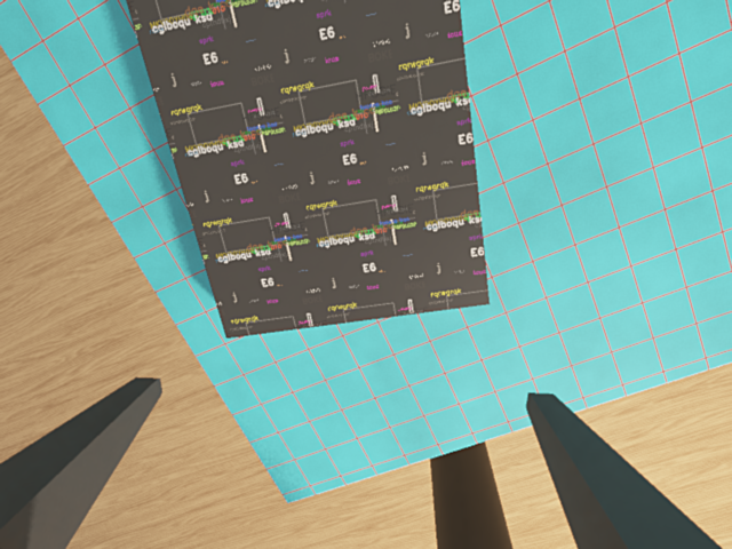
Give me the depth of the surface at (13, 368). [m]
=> Approximately 1.351 m
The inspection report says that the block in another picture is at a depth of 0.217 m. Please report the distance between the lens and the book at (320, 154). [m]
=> Approximately 0.239 m
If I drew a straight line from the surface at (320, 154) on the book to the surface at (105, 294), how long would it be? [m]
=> Approximately 1.233 m
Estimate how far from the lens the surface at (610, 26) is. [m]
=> Approximately 0.23 m
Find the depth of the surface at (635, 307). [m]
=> Approximately 0.276 m
